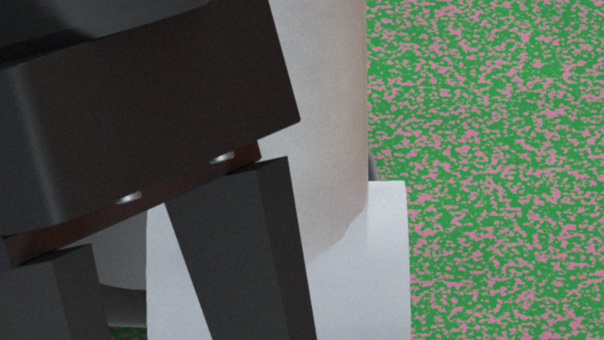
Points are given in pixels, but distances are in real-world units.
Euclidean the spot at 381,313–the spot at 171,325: 65 mm.
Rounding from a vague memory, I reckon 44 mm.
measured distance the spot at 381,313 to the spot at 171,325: 65 mm.
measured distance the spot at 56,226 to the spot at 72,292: 16 mm.
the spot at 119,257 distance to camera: 1226 mm.
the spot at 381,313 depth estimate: 904 mm.
